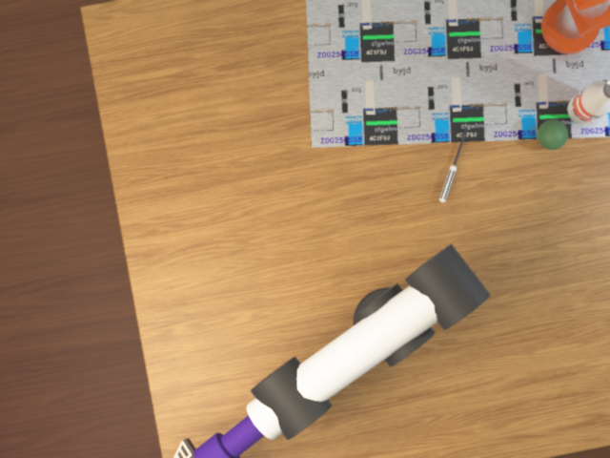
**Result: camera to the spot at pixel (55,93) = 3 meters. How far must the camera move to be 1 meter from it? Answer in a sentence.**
Going by the figure you gave, it's 2 meters.

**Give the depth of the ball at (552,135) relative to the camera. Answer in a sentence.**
The depth is 2.2 meters.

